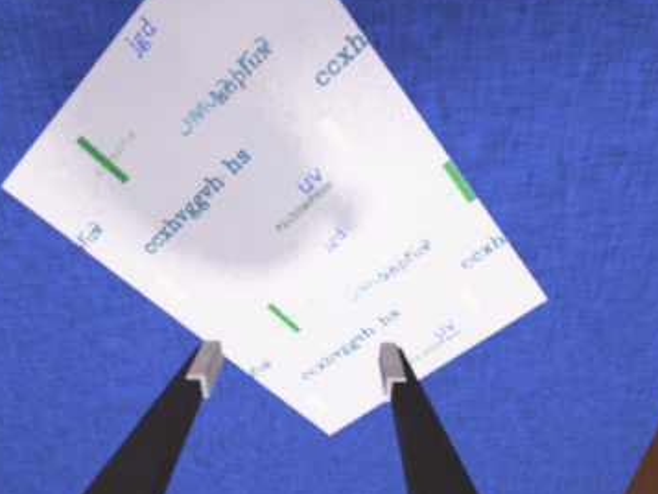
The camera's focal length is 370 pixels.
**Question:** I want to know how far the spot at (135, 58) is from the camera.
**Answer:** 0.196 metres.

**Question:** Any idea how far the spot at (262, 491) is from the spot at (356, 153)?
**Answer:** 0.33 metres.

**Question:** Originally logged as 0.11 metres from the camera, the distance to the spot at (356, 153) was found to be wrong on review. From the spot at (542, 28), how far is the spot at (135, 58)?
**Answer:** 0.212 metres.

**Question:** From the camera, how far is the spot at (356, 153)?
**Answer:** 0.219 metres.

